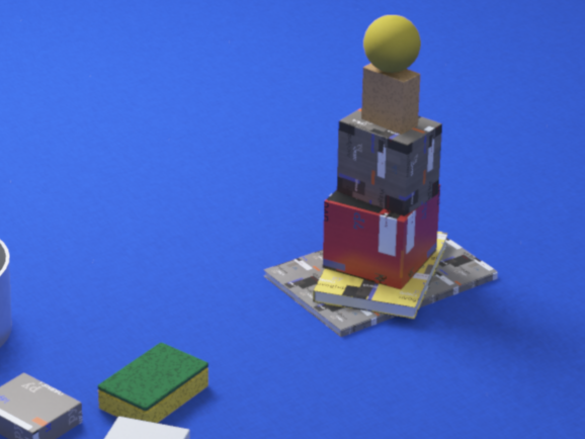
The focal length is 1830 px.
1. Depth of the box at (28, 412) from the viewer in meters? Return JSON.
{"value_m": 1.98}
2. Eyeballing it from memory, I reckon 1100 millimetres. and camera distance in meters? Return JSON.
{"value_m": 1.98}
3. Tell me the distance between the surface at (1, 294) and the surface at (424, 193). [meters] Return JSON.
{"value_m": 0.51}
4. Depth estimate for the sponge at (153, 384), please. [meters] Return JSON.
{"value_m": 2.02}
